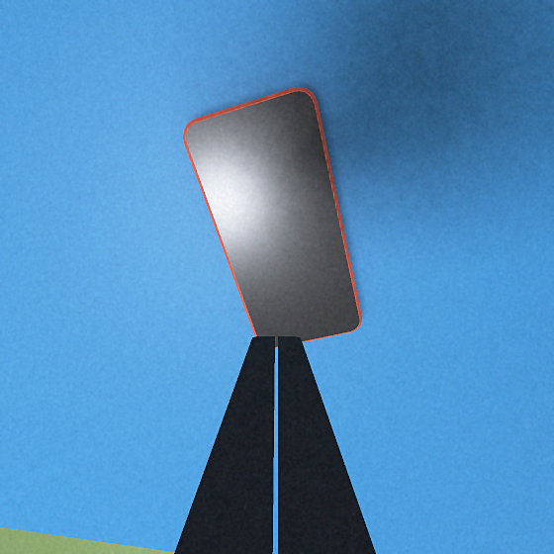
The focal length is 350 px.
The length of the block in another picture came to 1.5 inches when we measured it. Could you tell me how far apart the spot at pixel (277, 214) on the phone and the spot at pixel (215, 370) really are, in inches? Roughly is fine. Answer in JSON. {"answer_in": 5}
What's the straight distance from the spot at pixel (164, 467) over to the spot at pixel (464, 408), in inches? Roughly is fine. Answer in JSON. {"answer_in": 10}
